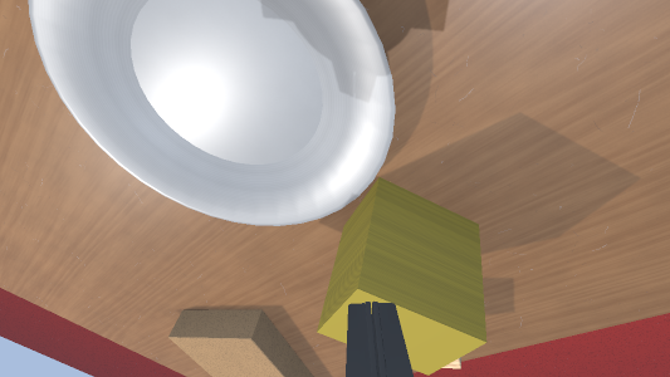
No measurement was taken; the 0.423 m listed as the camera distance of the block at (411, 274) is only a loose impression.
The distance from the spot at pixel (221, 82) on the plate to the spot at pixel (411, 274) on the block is 0.168 m.
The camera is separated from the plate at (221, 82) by 0.26 m.
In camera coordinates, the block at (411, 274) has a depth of 0.245 m.
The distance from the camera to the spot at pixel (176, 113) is 0.285 m.
